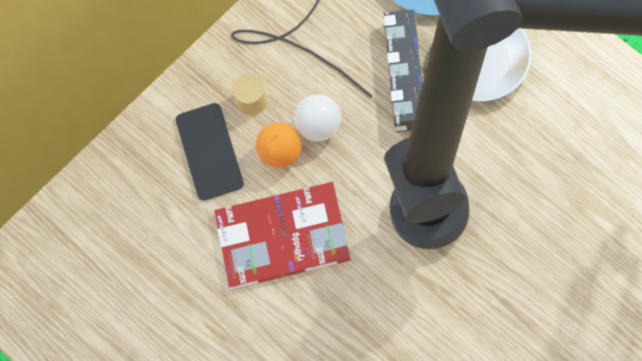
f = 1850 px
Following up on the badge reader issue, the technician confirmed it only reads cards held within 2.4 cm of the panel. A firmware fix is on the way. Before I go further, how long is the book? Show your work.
Distance from the camera ≈ 267.8 cm
Opposite edges: (222, 249), (341, 221)
Span in pixels = √((341 − 222)² + (249 − 221)²) = 122 px
True span = distance from the camera × span in pixels / focal length = 267.8 × 122 / 1850 = 17.7 cm
